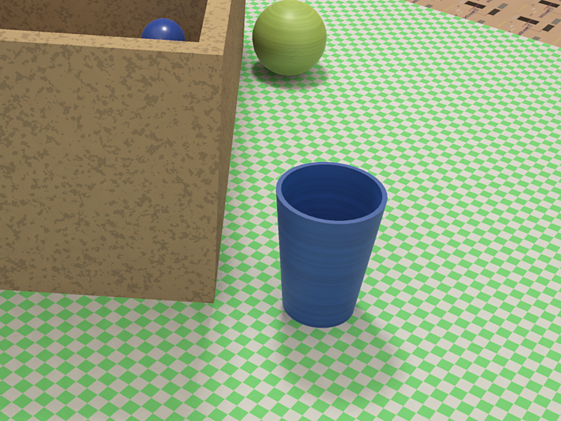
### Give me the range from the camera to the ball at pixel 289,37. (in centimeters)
81.1 cm

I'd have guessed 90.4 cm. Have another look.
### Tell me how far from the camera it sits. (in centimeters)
81.1 cm

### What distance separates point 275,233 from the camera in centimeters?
65.5 cm

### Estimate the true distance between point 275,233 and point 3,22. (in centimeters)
38.9 cm

